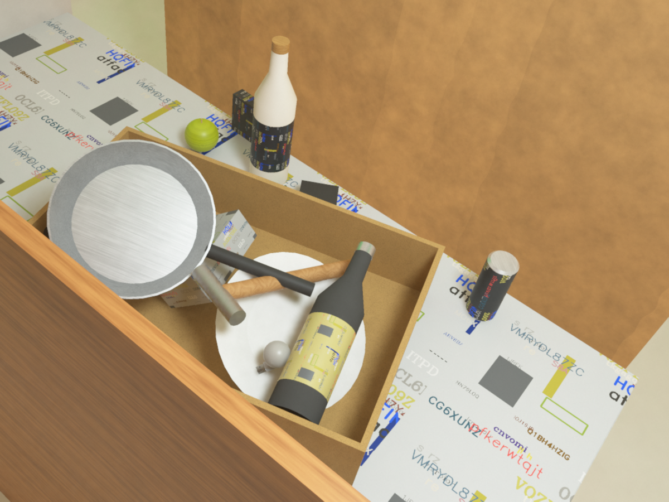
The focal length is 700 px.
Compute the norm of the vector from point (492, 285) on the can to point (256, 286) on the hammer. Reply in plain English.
In the real scene, point (492, 285) on the can and point (256, 286) on the hammer are separated by 39.2 cm, point to point.

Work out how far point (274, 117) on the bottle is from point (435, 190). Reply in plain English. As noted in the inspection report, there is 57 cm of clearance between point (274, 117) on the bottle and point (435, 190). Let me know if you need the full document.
The direct distance between point (274, 117) on the bottle and point (435, 190) works out to 57 cm.

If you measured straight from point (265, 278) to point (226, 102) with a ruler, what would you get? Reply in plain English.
Point (265, 278) and point (226, 102) are 109.1 cm apart.

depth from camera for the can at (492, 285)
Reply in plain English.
The z-distance from the camera to the can at (492, 285) is 113.9 cm.

